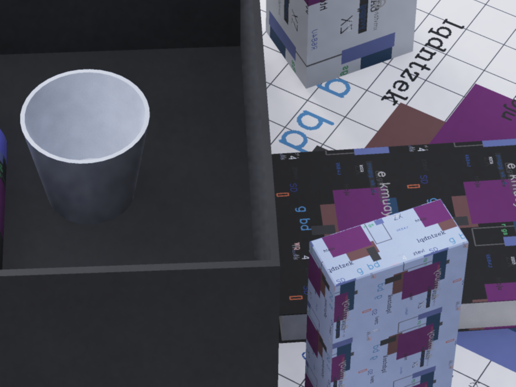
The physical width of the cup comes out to 0.08 meters.
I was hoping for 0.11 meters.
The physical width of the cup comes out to 0.08 meters.
